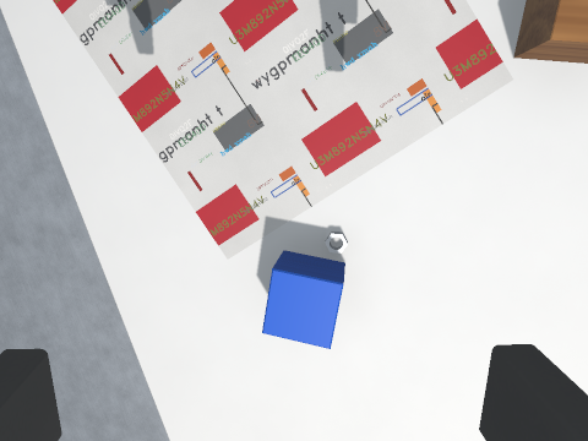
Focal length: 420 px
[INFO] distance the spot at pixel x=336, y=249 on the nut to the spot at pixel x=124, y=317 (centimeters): 17
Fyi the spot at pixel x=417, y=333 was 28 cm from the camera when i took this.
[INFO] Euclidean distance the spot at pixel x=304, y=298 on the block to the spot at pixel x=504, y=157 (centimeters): 14
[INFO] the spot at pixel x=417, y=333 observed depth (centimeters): 28
